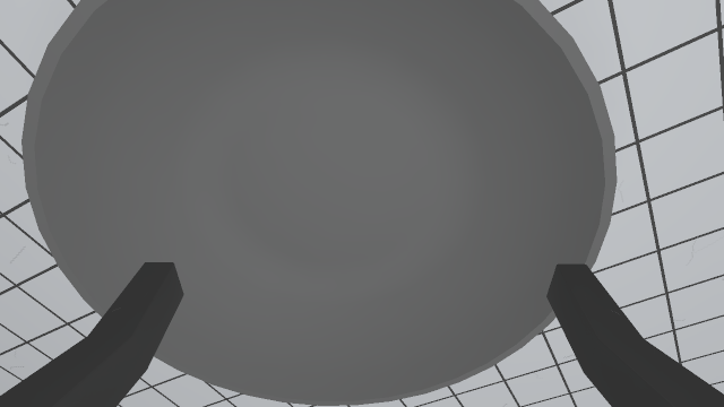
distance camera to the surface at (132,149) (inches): 5
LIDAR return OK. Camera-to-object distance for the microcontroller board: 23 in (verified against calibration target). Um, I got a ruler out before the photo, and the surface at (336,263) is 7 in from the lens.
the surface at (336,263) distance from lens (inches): 7
